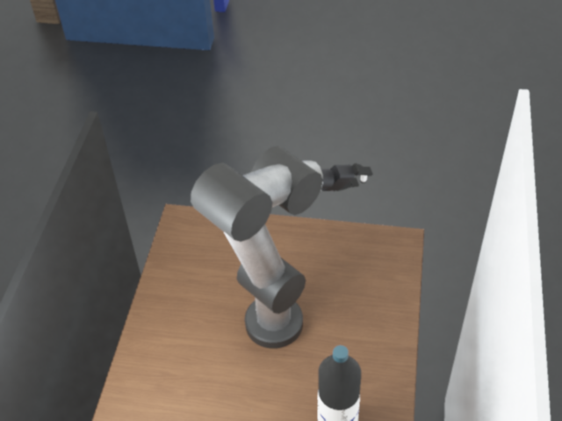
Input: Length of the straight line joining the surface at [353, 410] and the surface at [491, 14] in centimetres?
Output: Roughly 321 centimeters in a straight line.
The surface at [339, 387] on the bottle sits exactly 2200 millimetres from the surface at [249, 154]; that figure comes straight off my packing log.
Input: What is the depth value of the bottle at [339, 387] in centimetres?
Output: 162 centimeters.
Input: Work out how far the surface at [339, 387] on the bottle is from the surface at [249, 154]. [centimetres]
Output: It comes to 220 centimeters.
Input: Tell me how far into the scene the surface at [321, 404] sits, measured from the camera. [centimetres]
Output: The camera is 171 centimeters from the surface at [321, 404].
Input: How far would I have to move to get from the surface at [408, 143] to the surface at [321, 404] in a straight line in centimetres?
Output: I get 221 centimeters.
